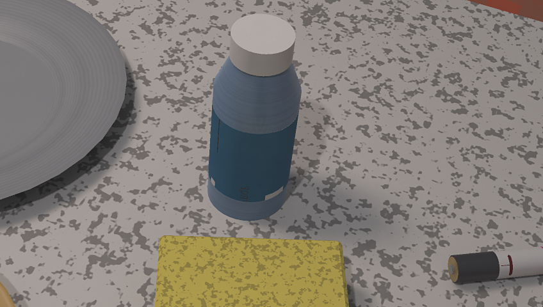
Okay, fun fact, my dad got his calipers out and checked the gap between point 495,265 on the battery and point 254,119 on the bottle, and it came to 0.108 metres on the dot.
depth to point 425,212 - 0.371 metres.
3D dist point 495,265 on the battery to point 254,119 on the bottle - 0.108 metres.
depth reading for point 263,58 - 0.307 metres.
